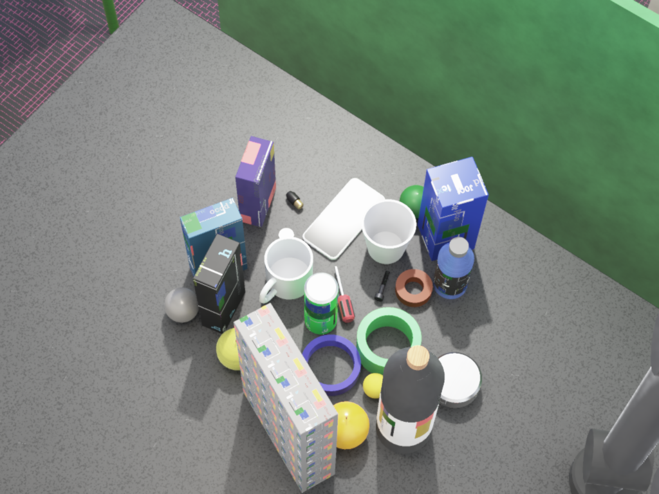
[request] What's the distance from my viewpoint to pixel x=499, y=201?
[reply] 2.57 m
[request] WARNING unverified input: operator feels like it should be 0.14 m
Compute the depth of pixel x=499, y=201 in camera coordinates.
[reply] 2.57 m
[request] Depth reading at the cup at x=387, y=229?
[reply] 2.18 m
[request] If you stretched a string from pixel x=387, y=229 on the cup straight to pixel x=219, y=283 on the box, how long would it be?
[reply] 0.36 m
